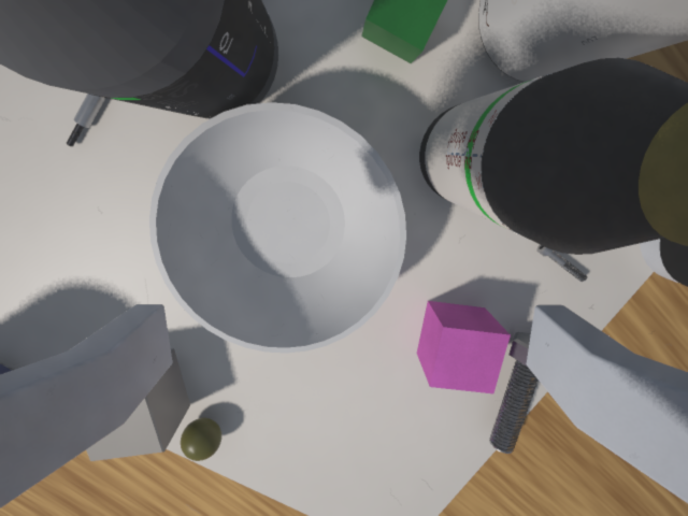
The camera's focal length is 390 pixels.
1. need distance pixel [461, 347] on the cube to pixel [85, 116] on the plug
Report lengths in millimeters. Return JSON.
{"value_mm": 230}
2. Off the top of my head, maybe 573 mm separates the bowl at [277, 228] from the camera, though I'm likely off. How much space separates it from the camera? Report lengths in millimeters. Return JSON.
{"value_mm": 222}
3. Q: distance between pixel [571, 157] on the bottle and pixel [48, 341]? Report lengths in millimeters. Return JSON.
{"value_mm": 291}
